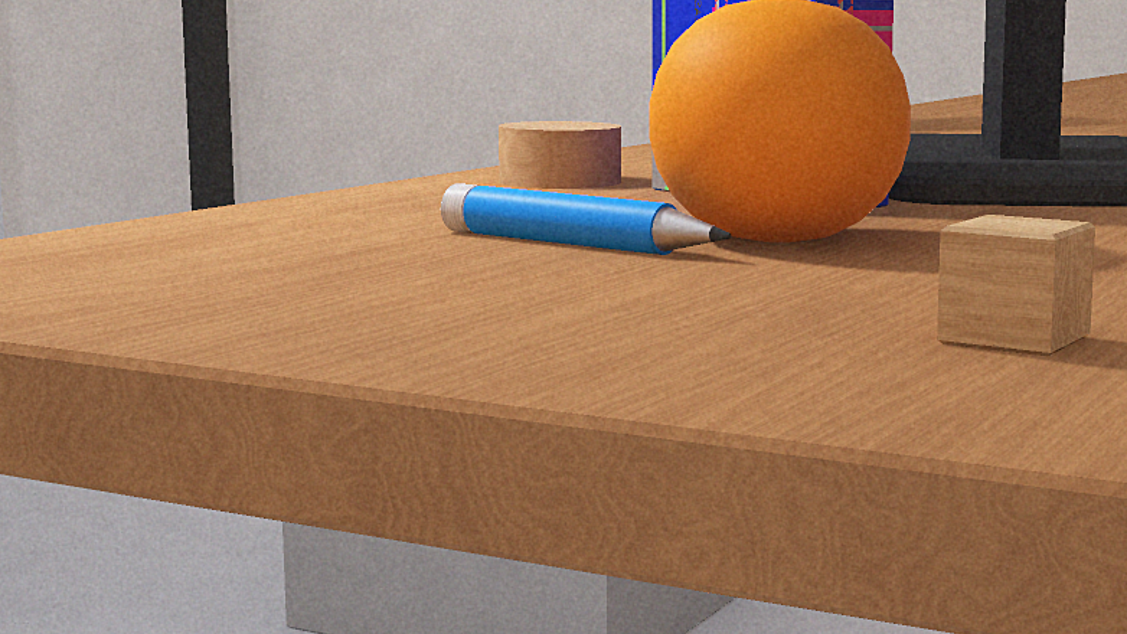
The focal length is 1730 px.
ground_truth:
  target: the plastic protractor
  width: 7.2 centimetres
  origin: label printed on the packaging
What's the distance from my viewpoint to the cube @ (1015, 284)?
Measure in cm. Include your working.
True span ≈ 3.5 cm
Endpoints: (939, 281), (1092, 288)
Span in the image = sqrt((1092 - 939)^2 + (288 - 281)^2) = 153 px
Distance from the camera = focal length * true span / span in the image = 1730 * 3.5 / 153 = 39.6 cm
